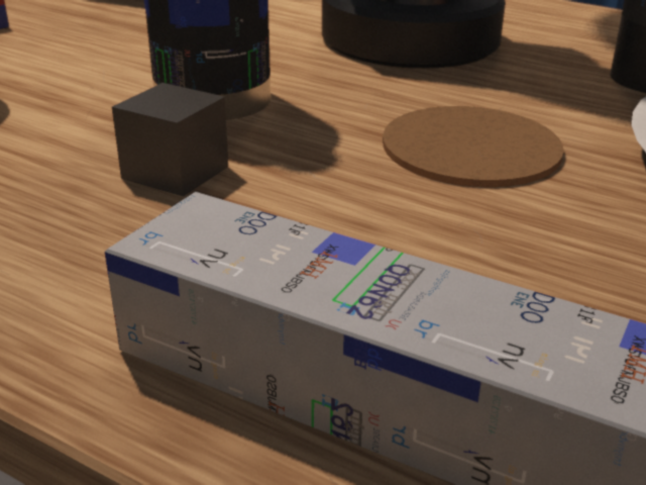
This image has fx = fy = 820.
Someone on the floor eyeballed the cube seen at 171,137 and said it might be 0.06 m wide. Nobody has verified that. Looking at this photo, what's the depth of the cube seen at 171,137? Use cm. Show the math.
Real size ≈ 5.0 cm
Edge pixels: (116, 143), (226, 136)
Size in the image = √((226 − 116)² + (143 − 136)²) = 110 px
Distance from the camera = focal length × real size ÷ size in the image = 820 × 5.0 ÷ 110 = 37.3 cm
